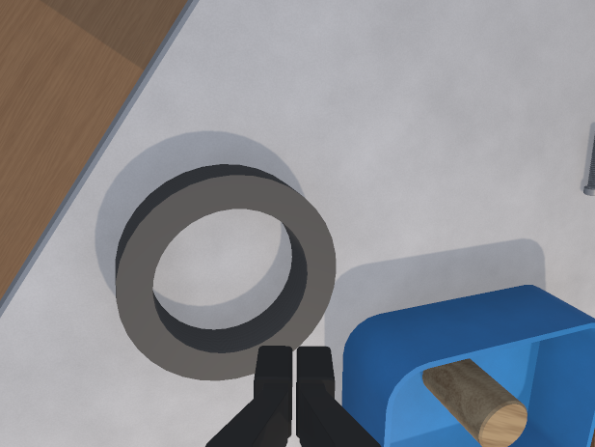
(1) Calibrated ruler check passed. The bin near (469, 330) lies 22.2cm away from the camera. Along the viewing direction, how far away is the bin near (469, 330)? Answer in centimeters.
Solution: 22.2cm
